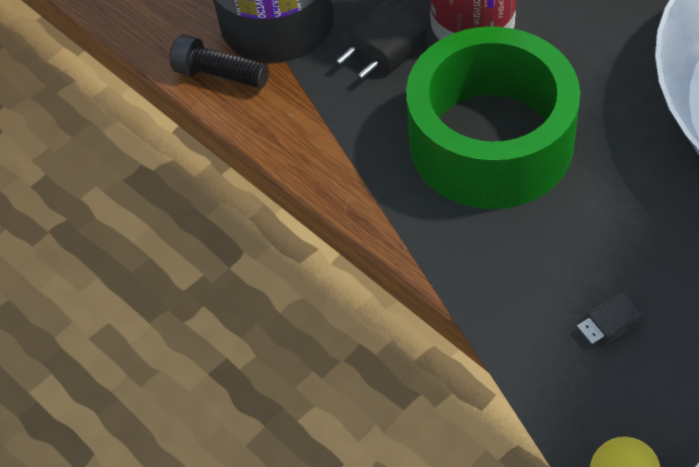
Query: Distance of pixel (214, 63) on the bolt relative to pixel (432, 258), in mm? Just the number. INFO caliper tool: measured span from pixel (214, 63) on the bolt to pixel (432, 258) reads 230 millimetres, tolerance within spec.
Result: 230
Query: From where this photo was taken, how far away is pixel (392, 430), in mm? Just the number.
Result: 1740
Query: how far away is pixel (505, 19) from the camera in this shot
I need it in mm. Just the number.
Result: 894
